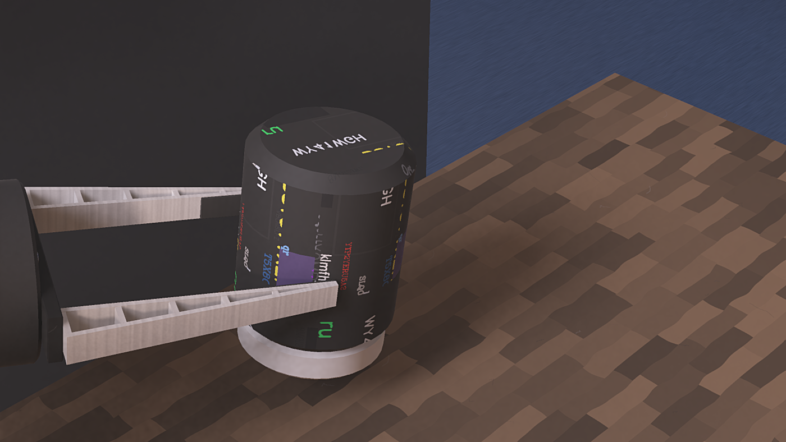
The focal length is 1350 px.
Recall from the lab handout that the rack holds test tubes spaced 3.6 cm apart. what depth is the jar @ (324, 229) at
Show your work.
Real size ≈ 12.0 cm
Opposite edges: (313, 378), (334, 107)
Apparent size = √((334 − 313)² + (378 − 107)²) = 272 px
Distance from the camera = focal length × real size / apparent size = 1350 × 12.0 / 272 = 59.6 cm
